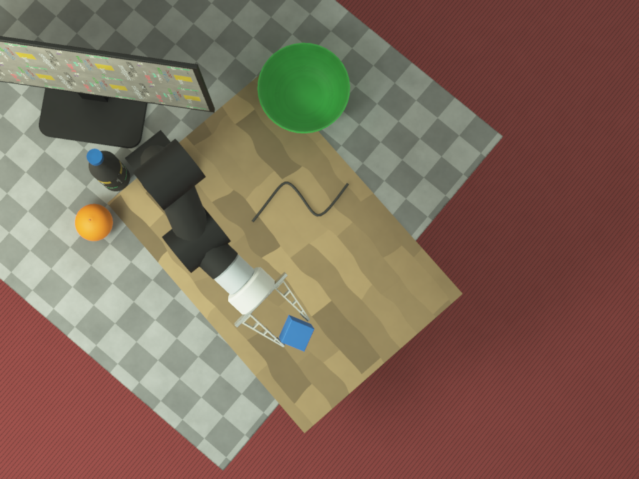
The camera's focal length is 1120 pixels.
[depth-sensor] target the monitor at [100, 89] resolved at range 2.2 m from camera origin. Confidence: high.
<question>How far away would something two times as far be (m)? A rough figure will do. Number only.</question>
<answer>4.4</answer>
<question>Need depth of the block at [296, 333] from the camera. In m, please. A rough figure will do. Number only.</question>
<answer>2</answer>
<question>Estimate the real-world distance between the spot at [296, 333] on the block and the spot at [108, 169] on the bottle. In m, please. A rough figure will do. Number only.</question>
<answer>0.5</answer>
